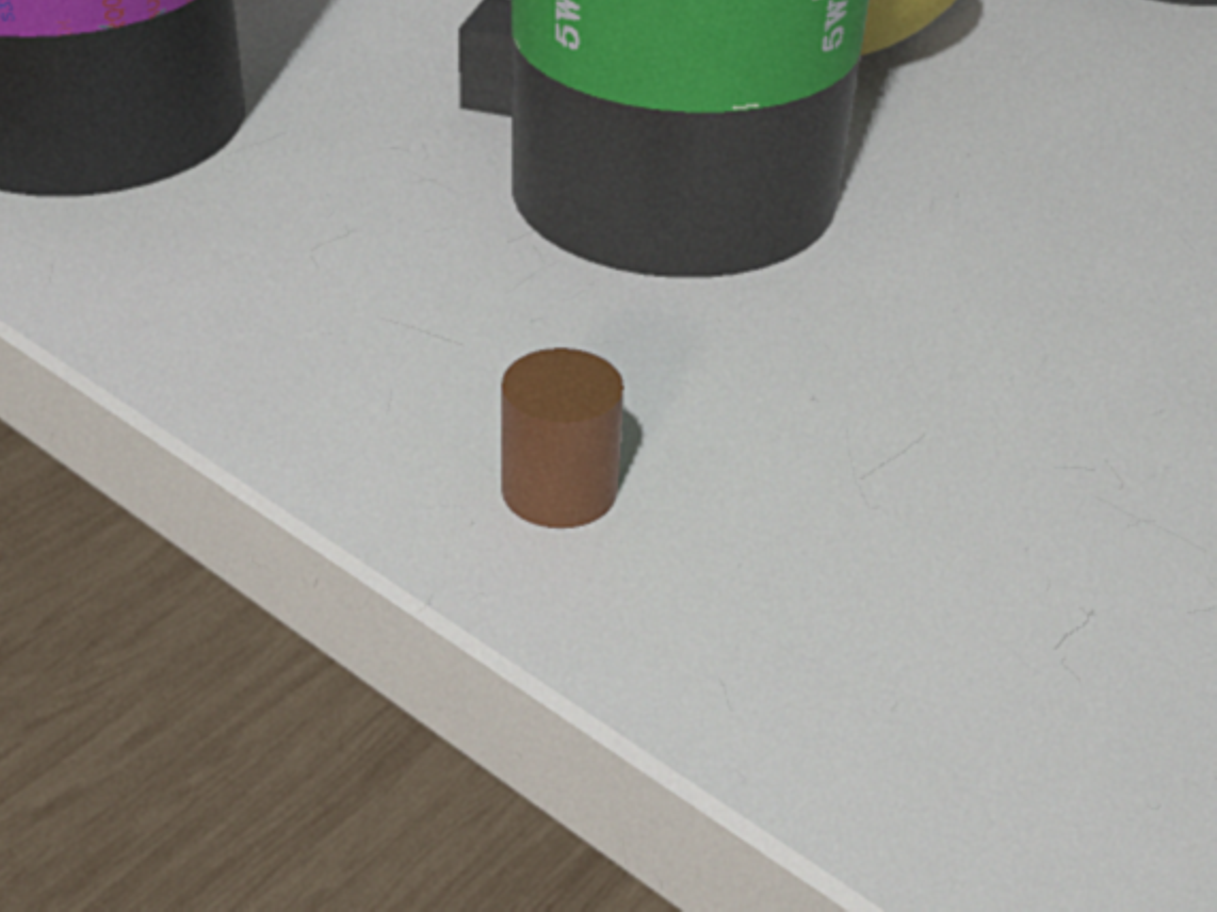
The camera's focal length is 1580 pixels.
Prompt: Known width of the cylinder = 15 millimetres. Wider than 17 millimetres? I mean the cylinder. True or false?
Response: False.

